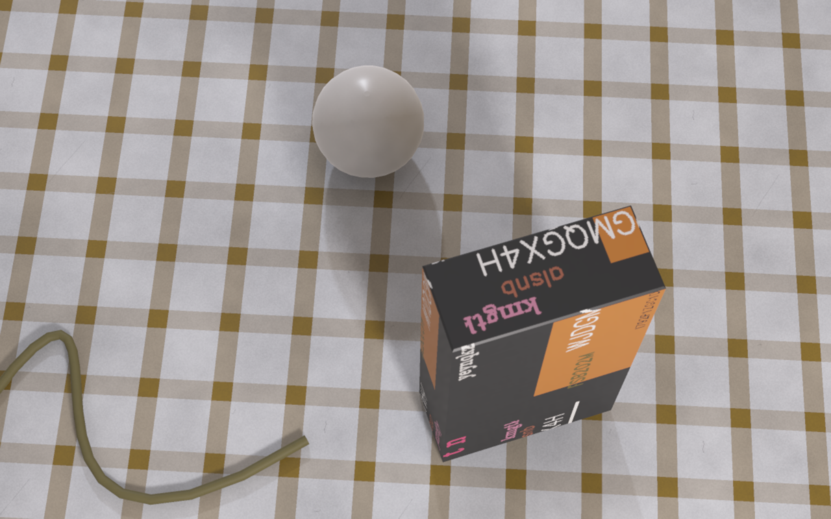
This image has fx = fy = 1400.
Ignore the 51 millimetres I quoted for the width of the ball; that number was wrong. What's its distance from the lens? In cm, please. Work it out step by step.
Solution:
Physical size ~ 5.5 cm
Edge pixels: (312, 121), (423, 121)
Size in the image = 423 - 312 = 111 px
Depth = focal length * physical size / size in the image = 1400 * 5.5 / 111 = 69.4 cm
